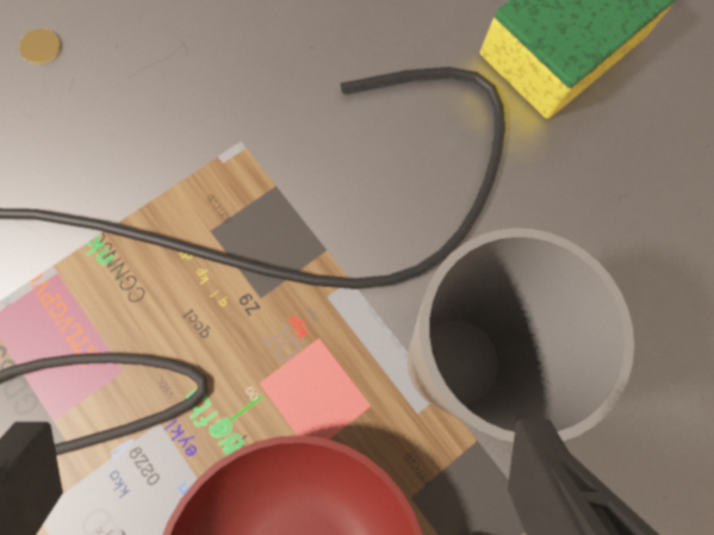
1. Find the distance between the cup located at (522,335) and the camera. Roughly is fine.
around 25cm
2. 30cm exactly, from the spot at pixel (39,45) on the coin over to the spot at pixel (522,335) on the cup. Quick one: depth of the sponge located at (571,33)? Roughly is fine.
around 30cm
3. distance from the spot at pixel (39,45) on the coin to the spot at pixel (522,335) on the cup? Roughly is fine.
30cm
